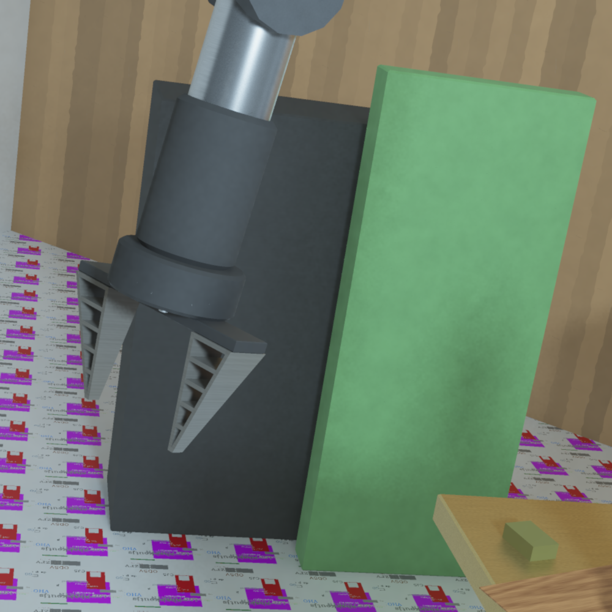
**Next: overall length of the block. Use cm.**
4.8 cm

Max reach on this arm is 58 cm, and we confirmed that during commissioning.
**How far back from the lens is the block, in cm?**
103.9 cm

